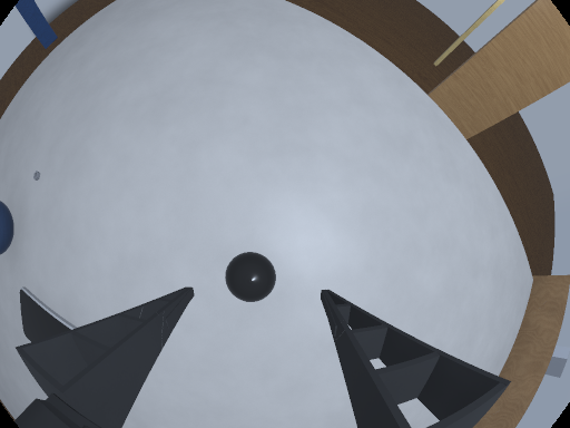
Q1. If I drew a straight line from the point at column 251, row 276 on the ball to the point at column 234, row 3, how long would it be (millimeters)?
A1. approx. 359 mm

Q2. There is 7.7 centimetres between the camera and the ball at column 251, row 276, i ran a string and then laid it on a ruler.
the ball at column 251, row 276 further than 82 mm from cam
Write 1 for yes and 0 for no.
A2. 0

